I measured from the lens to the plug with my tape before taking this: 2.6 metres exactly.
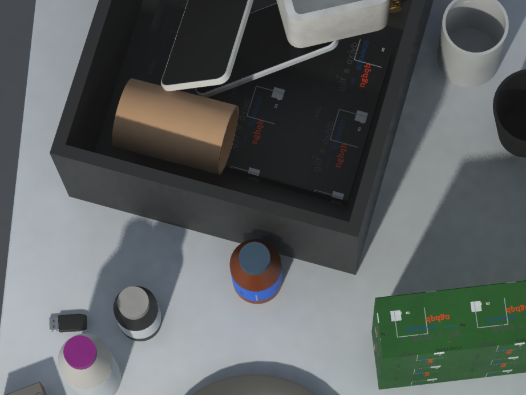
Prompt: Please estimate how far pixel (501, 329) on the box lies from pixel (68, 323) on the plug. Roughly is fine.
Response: 0.5 metres.

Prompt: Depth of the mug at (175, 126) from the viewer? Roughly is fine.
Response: 2.5 metres.

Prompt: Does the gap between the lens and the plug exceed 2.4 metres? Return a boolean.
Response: True

